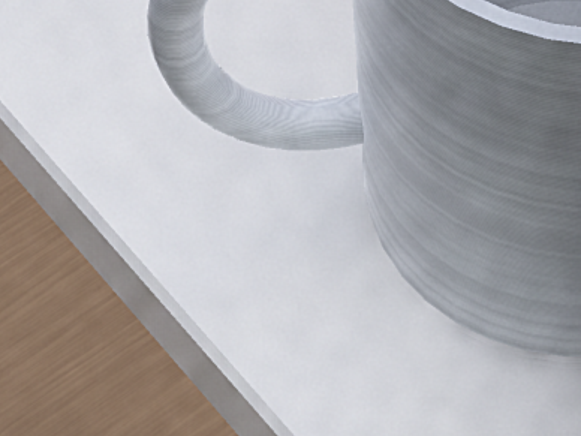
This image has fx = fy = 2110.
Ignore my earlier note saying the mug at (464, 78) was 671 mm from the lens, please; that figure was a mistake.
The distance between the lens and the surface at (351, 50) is 444 mm.
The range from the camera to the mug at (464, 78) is 338 mm.
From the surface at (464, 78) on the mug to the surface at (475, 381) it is 83 mm.
